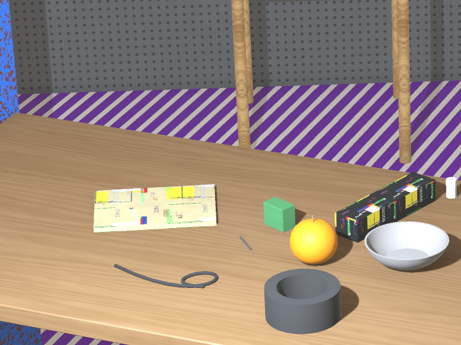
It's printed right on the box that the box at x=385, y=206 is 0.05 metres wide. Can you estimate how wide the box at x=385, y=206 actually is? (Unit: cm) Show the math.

Actual size = 5.0 cm (from the question)
There's nothing to calculate: the width is 5.0 cm.
